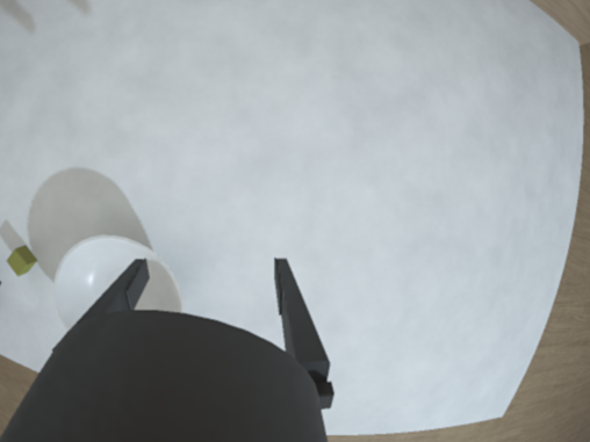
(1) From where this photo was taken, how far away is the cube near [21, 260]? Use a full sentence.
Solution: Seen from the camera, the cube near [21, 260] lies at a depth of 10.2 inches.
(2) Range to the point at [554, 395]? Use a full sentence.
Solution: The range from the camera to the point at [554, 395] is 59.6 inches.
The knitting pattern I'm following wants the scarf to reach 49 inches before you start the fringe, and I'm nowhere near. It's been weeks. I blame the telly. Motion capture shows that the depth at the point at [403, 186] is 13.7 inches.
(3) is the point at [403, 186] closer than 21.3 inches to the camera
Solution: Yes
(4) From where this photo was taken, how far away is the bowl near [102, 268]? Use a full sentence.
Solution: Measured from the camera, the bowl near [102, 268] is 11.6 inches away.
